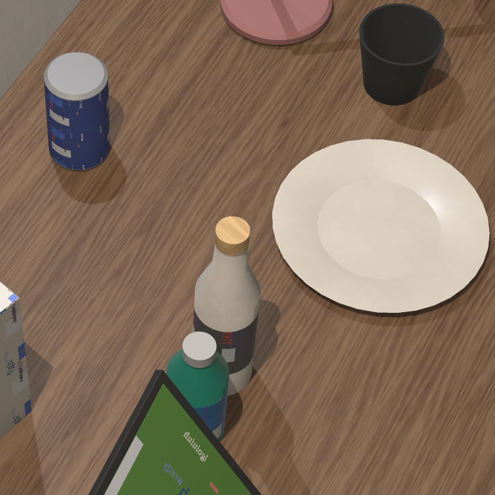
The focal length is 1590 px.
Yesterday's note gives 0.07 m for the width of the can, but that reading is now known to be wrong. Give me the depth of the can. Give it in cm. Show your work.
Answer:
True span ≈ 6.4 cm
Edges: (46, 111), (108, 110)
Span in the image = √((108 - 46)² + (111 - 110)²) = 62 px
Distance from the camera = focal length × true span / span in the image = 1590 × 6.4 / 62 = 164.1 cm
